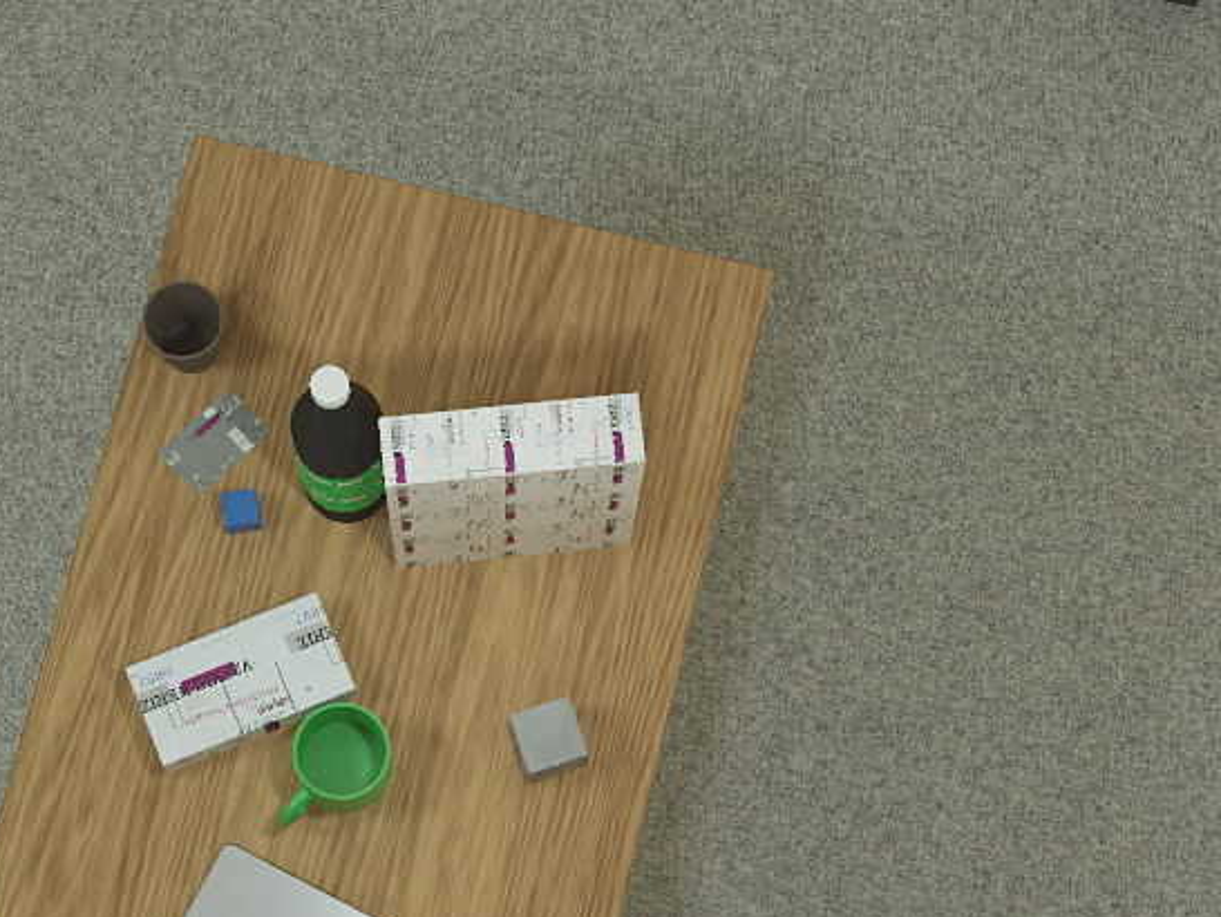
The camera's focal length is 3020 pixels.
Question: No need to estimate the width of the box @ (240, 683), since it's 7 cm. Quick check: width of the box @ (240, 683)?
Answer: 7 cm.

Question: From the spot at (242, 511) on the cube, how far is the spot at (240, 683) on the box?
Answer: 11 cm.

